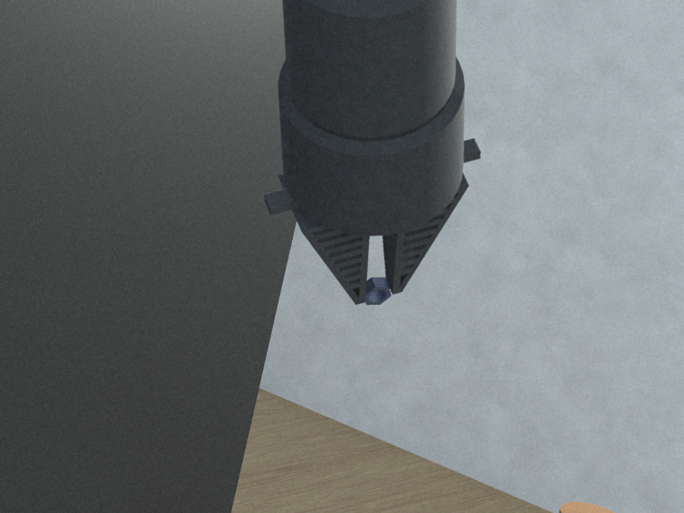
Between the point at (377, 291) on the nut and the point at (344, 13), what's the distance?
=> That's roughly 23.6 cm.
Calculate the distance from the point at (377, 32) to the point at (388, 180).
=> Somewhere around 8.9 cm.
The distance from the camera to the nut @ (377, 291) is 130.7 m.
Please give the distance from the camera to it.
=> About 130.7 cm, going by the photo. Is 130.7 m a typo?
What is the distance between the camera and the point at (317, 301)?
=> It's 395 cm away.
